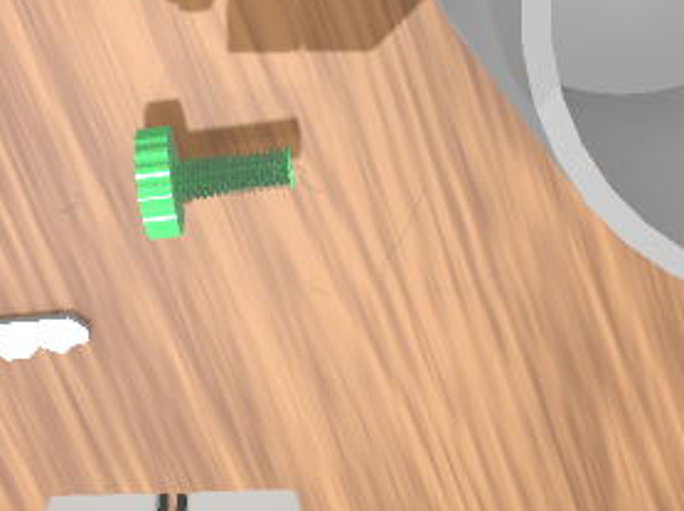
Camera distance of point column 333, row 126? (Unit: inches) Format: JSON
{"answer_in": 8.6}

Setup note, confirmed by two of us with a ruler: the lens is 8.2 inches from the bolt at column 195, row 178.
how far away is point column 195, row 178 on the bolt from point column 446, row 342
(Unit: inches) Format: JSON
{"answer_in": 2.4}

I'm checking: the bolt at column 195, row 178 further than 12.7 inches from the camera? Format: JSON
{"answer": false}

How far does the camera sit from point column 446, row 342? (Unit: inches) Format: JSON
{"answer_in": 9.3}

